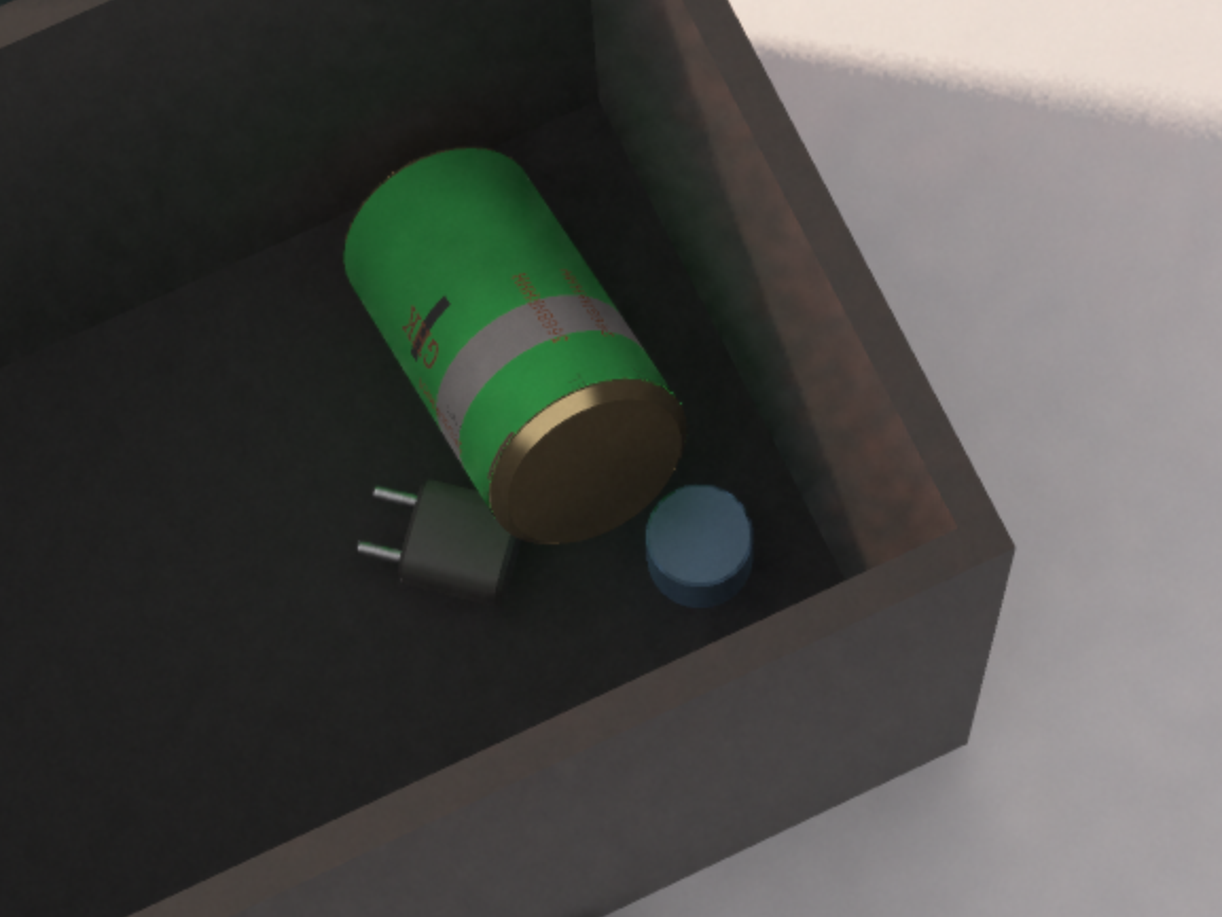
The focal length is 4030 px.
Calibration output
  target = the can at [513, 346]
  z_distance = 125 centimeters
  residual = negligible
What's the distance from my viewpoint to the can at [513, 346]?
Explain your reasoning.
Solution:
Distance from the camera = 125.0 cm (as stated)
Answer: 125.0 cm
